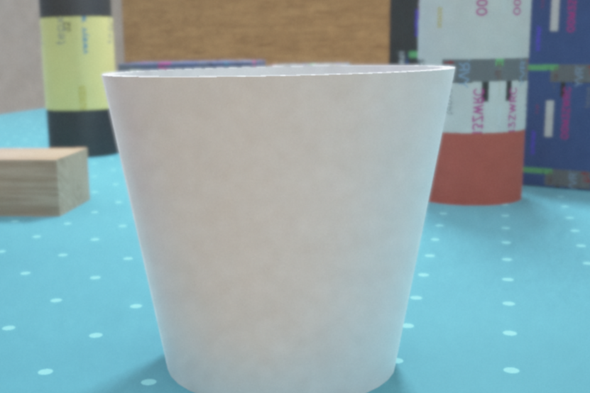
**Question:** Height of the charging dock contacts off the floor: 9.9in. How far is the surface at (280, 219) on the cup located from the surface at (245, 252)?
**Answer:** It's about 0.5in.

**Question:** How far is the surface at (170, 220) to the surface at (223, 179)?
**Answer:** Close to 0.8in.

